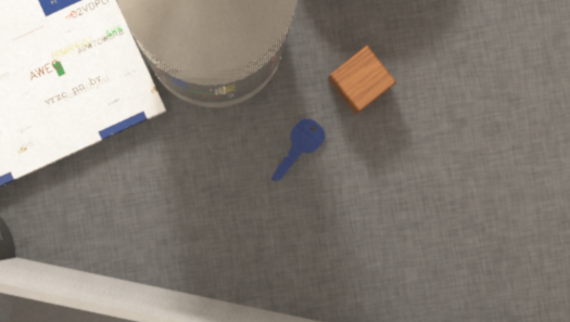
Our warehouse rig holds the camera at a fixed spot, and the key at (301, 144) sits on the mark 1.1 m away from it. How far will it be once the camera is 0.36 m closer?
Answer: 0.74 m.
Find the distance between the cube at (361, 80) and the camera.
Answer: 1.072 m.
